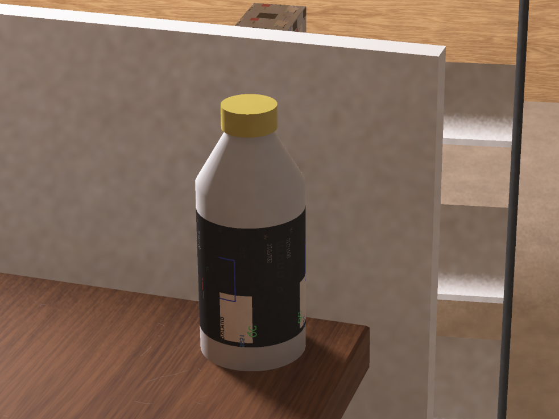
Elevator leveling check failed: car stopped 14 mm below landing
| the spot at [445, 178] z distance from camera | 3151 mm |
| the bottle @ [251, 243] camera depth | 881 mm |
